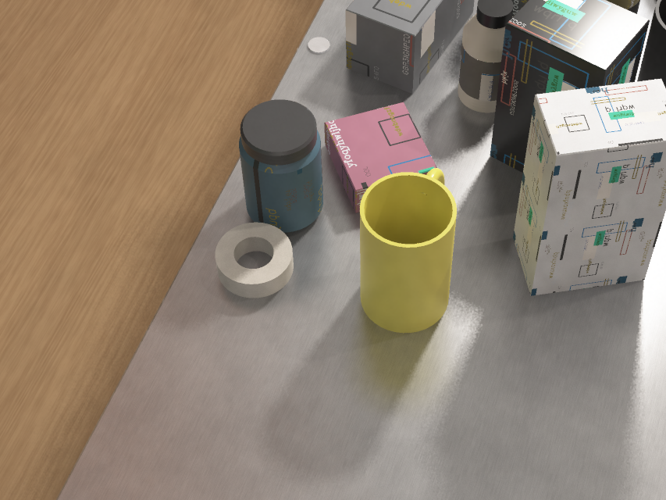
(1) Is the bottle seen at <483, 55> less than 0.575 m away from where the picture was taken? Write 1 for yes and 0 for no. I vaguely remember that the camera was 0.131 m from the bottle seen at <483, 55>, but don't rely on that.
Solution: 0
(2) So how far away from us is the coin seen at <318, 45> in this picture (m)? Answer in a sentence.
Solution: Seen from the camera, the coin seen at <318, 45> lies at a depth of 1.152 m.
